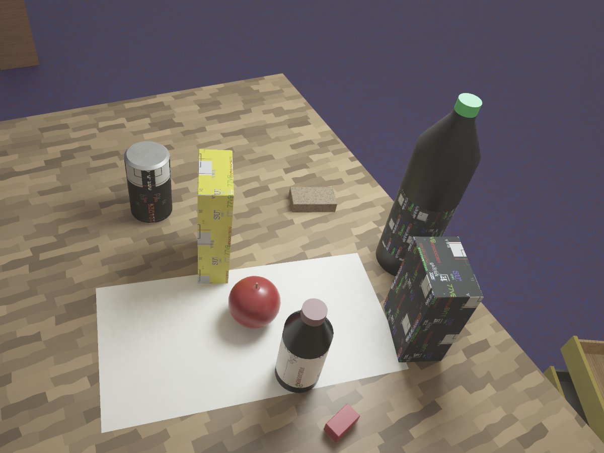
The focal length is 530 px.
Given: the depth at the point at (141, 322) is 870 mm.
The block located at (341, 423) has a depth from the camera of 780 mm.
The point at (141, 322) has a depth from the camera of 870 mm.
